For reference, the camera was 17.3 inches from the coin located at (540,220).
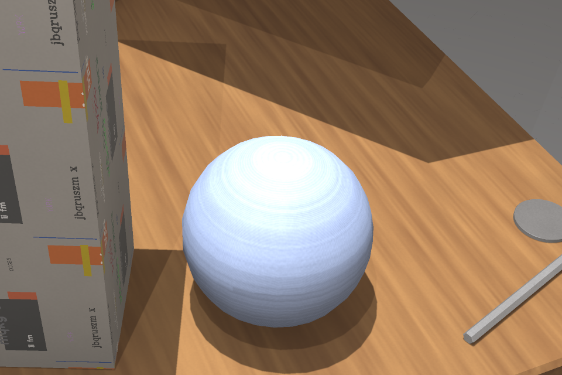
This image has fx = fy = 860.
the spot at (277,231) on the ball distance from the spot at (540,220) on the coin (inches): 6.9
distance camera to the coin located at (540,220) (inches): 17.3
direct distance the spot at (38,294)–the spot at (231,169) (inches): 3.5
